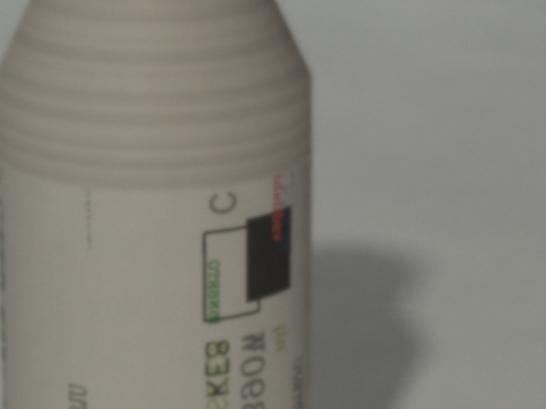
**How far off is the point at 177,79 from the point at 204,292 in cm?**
3.1 cm

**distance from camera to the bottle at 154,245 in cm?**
37 cm

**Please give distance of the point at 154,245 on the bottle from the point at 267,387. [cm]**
3 cm

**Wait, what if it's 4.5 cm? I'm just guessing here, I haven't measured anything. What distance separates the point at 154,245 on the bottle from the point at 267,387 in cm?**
3 cm

